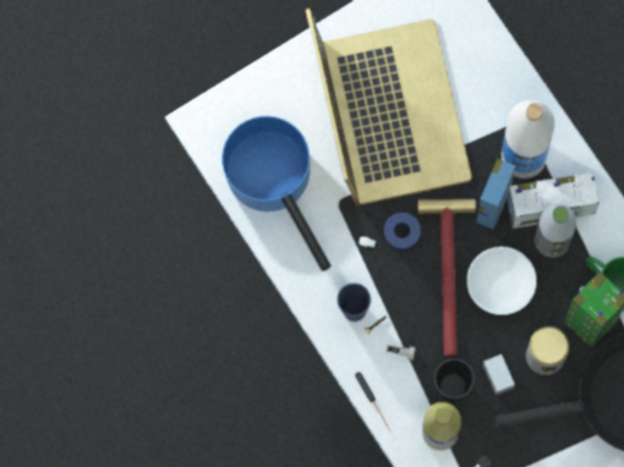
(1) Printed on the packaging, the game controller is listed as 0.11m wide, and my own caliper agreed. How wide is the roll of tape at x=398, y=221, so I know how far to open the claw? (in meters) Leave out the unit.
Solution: 0.07
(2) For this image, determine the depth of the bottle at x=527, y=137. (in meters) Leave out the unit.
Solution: 4.27
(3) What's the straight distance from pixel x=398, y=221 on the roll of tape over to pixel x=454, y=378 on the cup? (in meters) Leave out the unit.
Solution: 0.32
